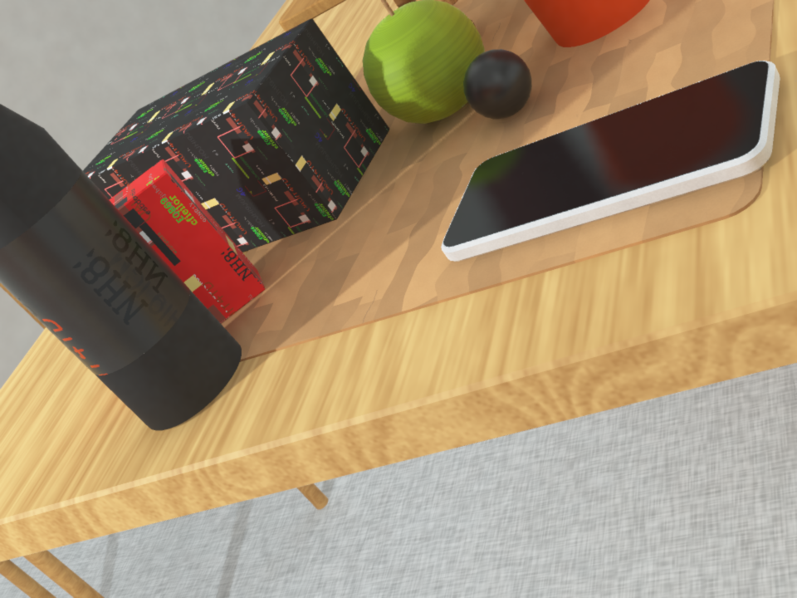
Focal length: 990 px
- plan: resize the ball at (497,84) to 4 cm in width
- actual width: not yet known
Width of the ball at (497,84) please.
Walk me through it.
Distance from the camera ~ 49.6 cm
Opposite edges: (473, 108), (521, 60)
Apparent size = sqrt((521 - 473)**2 + (108 - 60)**2) = 68 px
True size = distance from the camera * apparent size / focal length = 49.6 * 68 / 990 = 3.4 cm
